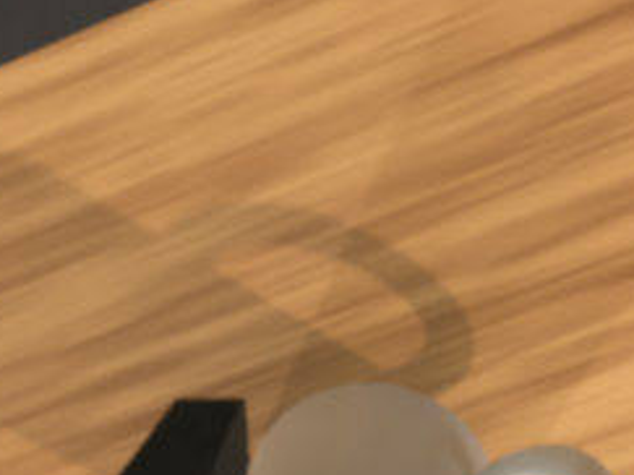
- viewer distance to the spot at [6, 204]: 12.4 in
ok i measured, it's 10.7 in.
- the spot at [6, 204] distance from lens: 10.7 in
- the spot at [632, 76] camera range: 9.6 in
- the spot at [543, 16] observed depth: 9.5 in
